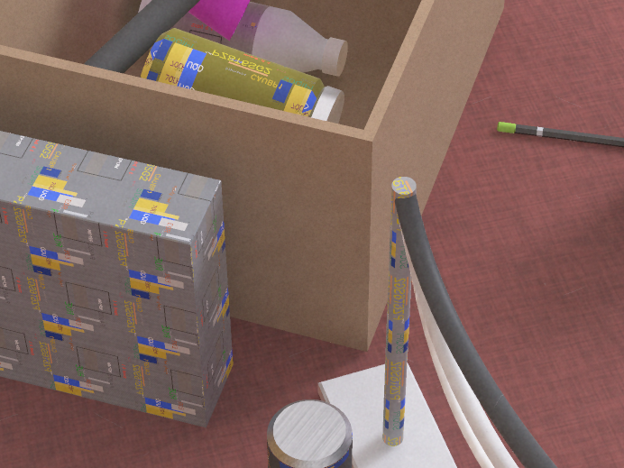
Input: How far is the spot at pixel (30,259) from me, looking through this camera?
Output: 1198 mm
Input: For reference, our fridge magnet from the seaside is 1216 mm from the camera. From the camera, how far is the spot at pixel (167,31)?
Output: 1349 mm
